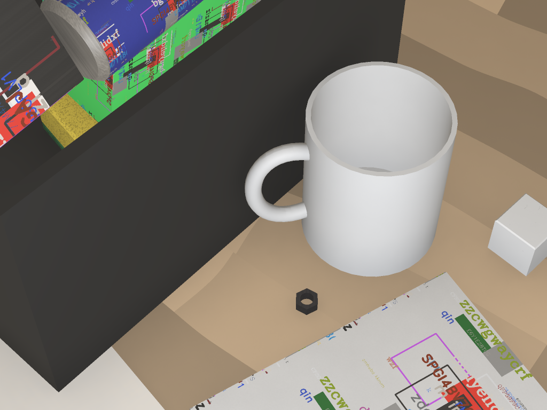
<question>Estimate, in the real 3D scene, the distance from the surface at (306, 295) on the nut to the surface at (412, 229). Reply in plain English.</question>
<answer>Approximately 7.5 cm.</answer>
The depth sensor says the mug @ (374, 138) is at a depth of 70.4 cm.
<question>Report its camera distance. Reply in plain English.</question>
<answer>Based on your figure, 70.4 cm.</answer>
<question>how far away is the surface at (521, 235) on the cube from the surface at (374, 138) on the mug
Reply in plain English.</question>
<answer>11.1 cm</answer>
